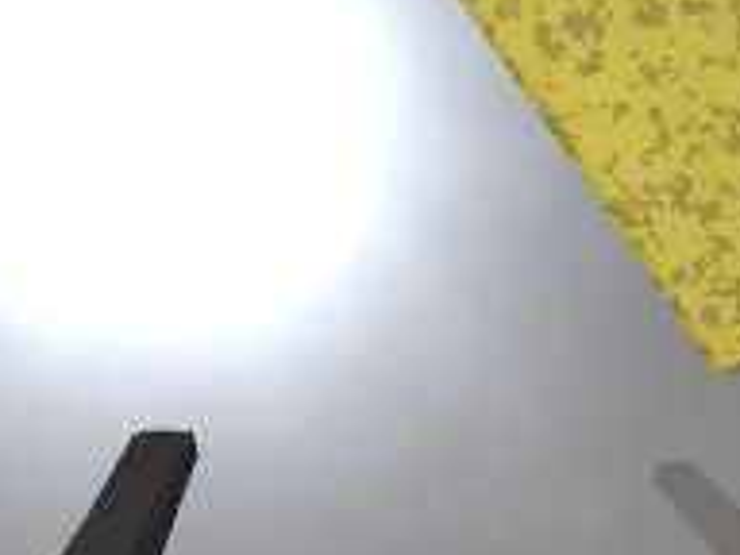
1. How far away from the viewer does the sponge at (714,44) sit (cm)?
~16.2 cm
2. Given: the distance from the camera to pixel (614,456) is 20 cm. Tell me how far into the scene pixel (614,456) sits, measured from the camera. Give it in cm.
20 cm
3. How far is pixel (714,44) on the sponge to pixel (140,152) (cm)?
~13.6 cm
